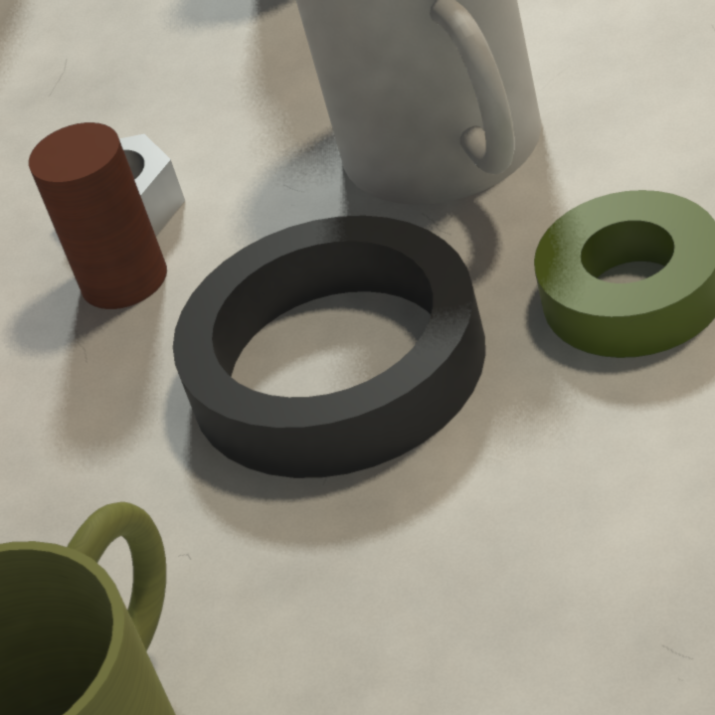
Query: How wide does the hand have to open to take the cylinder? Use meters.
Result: Approx. 0.032 metres
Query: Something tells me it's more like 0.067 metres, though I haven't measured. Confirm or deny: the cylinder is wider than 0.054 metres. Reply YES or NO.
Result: NO
